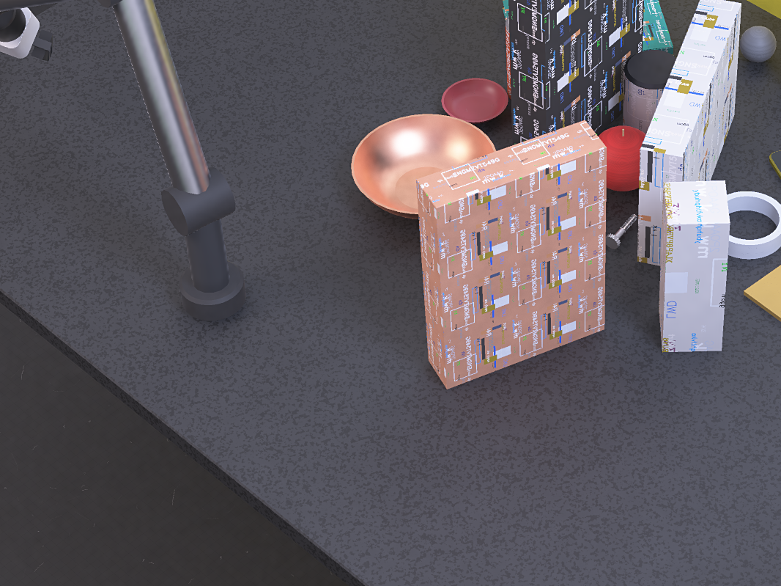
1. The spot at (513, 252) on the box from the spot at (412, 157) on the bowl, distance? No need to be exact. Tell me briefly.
Around 0.4 m, point to point.
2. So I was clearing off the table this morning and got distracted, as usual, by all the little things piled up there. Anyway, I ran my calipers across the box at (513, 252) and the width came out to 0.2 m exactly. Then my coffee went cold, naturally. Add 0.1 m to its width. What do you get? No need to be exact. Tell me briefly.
That comes to 0.3 m.
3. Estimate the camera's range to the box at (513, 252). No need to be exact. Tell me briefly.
The depth is 2.4 m.
